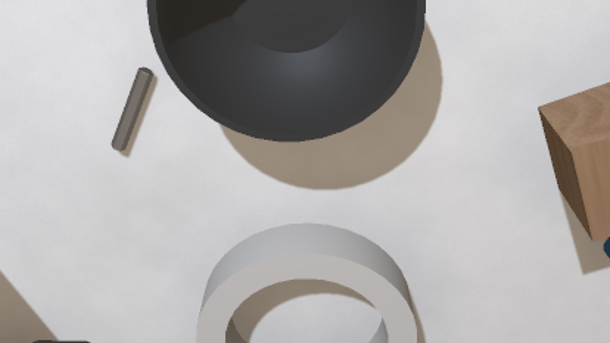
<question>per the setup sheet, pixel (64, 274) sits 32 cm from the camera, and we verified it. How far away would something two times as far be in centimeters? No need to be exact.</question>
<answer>64</answer>
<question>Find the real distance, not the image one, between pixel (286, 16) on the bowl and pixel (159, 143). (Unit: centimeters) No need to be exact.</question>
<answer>8</answer>
